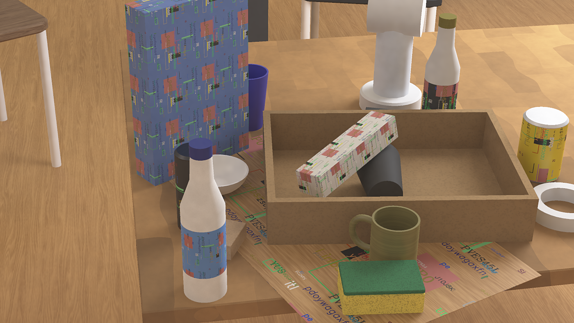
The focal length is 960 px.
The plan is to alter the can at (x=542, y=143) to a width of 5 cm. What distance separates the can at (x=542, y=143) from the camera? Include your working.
Actual size ≈ 7.2 cm
Edges: (519, 141), (563, 148)
Size in the image = √((563 - 519)² + (148 - 141)²) = 45 px
Depth = focal length · actual size / size in the image = 960 · 7.2 / 45 = 153.6 cm
